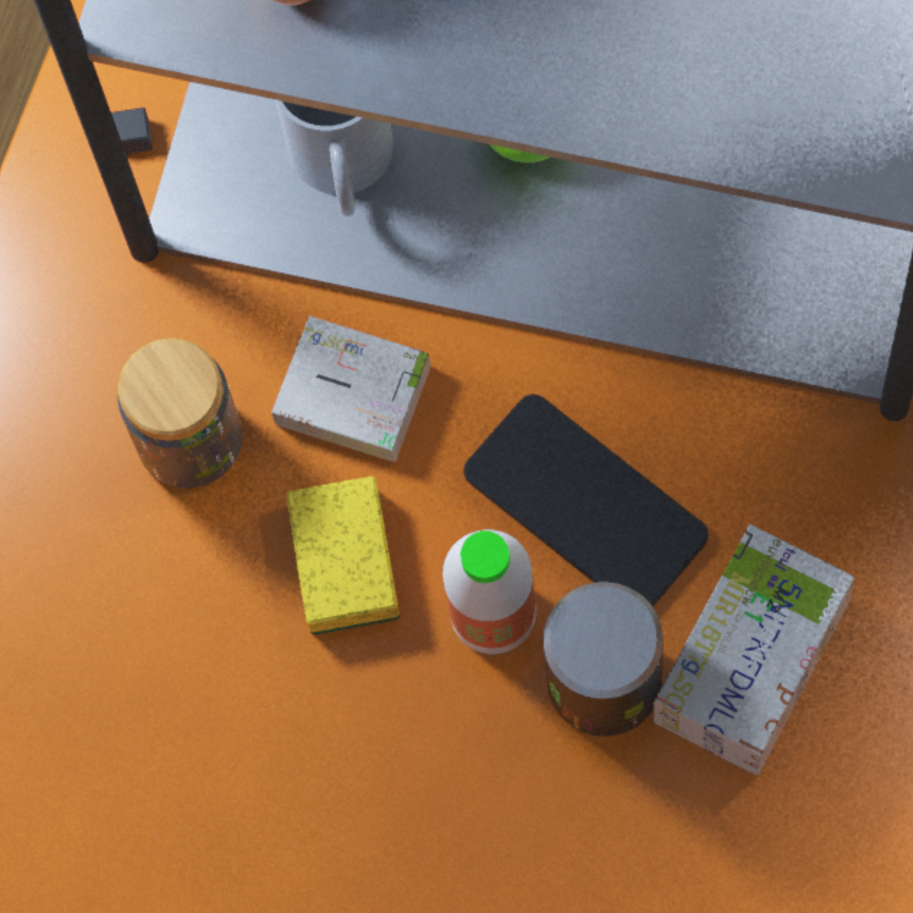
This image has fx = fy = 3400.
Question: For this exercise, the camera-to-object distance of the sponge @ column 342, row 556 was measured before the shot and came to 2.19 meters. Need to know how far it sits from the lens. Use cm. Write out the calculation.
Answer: Distance ≈ 219.0 cm (given)
No estimate is needed, so the answer is 219.0 cm.
